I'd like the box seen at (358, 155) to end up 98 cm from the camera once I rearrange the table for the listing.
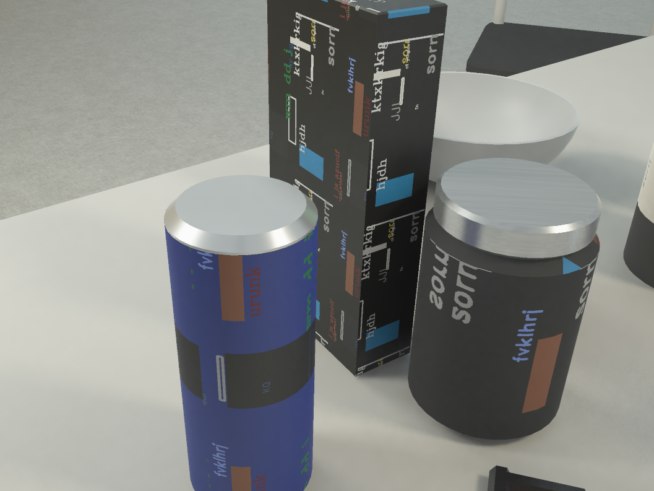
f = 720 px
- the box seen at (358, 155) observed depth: 32 cm
